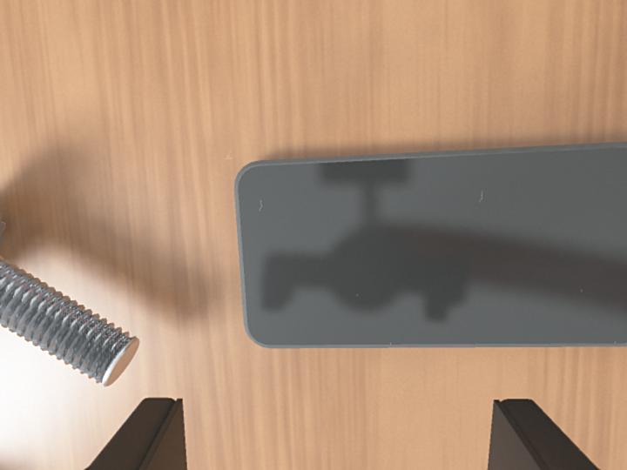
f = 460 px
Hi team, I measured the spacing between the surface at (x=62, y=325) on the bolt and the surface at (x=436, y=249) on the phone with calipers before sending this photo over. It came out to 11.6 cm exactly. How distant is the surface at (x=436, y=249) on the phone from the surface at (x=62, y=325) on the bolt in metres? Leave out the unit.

0.116

